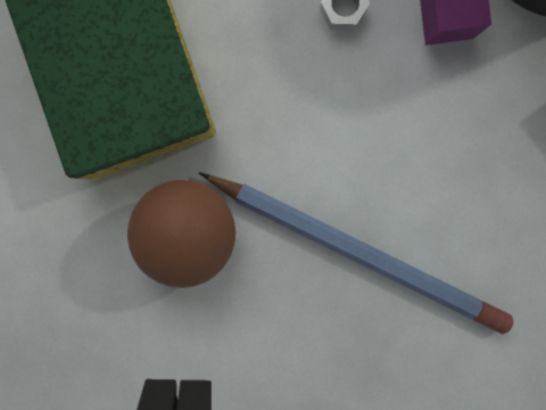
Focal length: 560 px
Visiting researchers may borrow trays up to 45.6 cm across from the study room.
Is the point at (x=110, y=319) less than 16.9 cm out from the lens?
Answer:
No
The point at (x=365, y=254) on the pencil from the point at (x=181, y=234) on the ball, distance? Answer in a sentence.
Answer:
The straight-line distance between the point at (x=365, y=254) on the pencil and the point at (x=181, y=234) on the ball is 7.4 cm.
